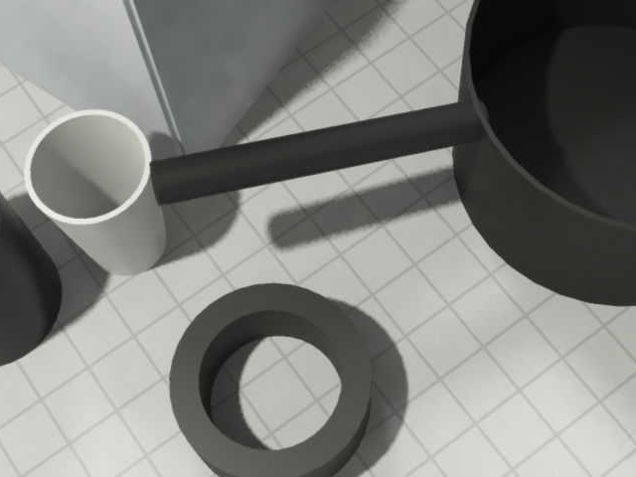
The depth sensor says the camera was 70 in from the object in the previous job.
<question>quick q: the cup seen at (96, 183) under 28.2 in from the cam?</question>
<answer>yep</answer>
